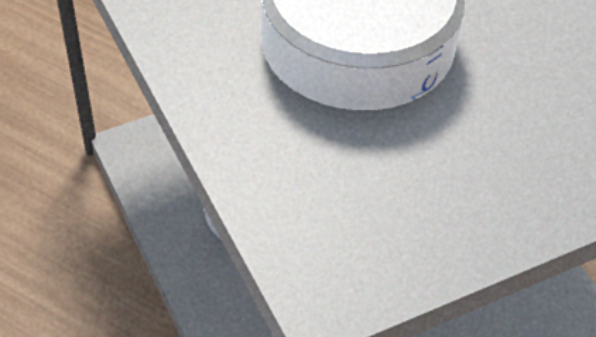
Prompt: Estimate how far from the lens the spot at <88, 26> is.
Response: Looks like 758 millimeters.

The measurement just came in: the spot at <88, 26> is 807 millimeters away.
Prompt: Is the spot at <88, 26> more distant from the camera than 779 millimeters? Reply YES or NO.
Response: YES

